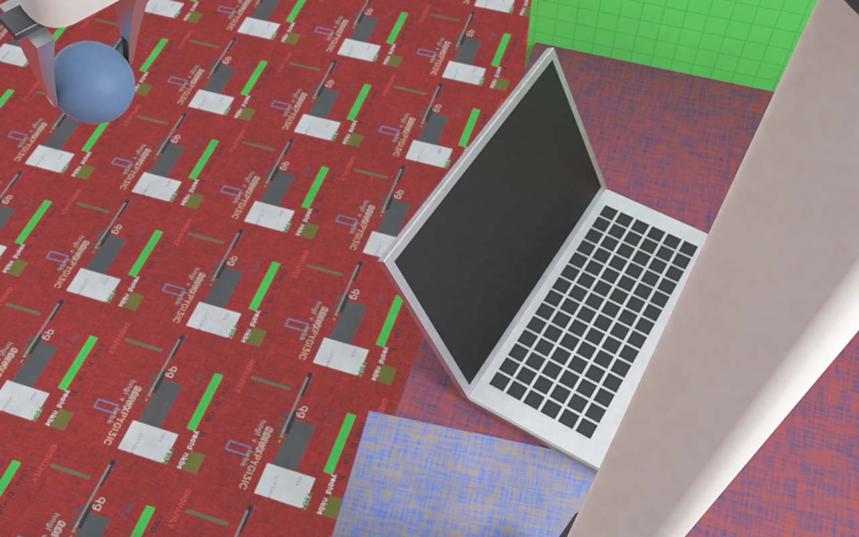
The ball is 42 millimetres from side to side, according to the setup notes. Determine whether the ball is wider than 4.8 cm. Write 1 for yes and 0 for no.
0
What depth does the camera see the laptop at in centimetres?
76.7
